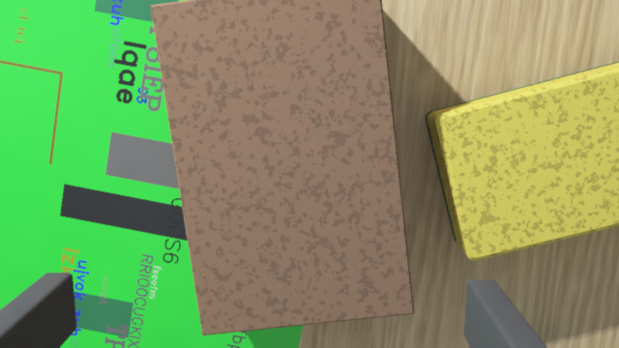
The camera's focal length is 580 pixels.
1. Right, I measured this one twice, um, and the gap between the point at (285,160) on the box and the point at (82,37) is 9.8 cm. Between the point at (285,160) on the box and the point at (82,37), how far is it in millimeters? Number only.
98
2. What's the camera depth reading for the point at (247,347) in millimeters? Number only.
232
